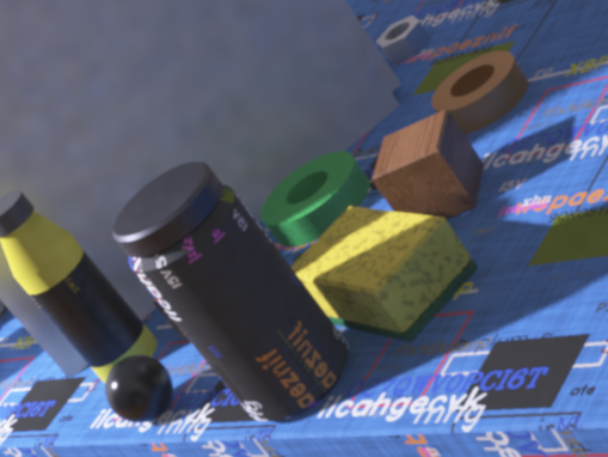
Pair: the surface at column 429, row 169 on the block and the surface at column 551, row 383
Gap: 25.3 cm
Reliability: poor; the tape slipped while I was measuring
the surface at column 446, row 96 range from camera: 100.7 cm
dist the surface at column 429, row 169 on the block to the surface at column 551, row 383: 19.8 cm
